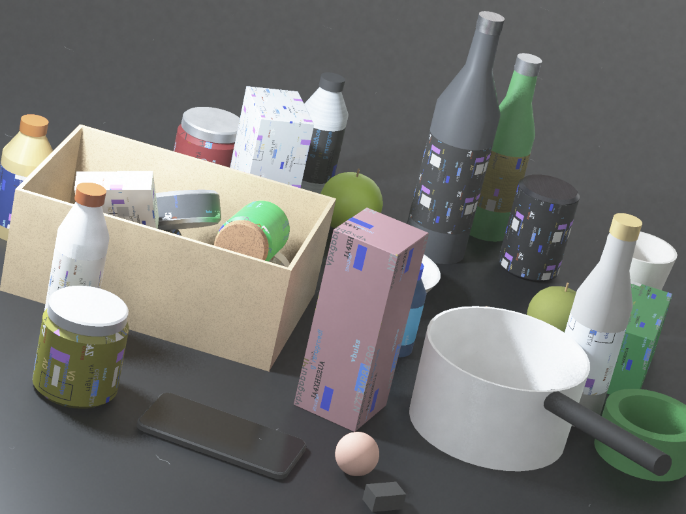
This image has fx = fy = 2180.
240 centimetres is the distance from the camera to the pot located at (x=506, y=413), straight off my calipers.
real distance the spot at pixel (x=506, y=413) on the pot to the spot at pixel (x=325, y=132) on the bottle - 68 centimetres
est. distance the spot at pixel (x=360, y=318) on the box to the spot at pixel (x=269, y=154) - 39 centimetres
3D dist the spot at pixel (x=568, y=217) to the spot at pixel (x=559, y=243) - 4 centimetres
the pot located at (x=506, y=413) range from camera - 240 centimetres
